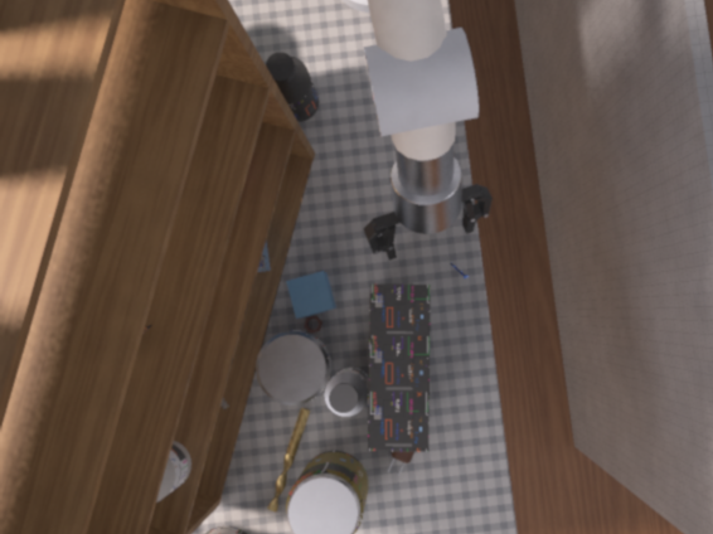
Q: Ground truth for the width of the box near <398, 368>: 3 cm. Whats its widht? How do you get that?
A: Actual span: about 3.0 cm (from the question)
So the width is 3.0 cm.
